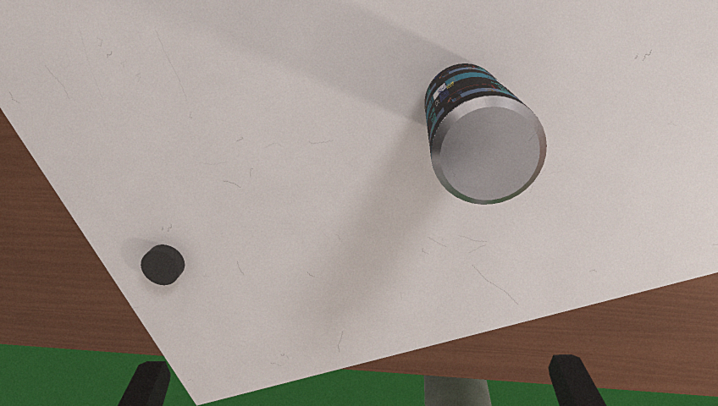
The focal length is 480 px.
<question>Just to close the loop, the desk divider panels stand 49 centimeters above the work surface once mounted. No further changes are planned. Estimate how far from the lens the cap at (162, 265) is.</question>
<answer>I'd say 41.1 centimeters.</answer>
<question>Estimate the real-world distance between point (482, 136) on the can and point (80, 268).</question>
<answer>That's roughly 38.8 centimeters.</answer>
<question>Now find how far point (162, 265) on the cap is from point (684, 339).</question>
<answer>44.4 centimeters</answer>
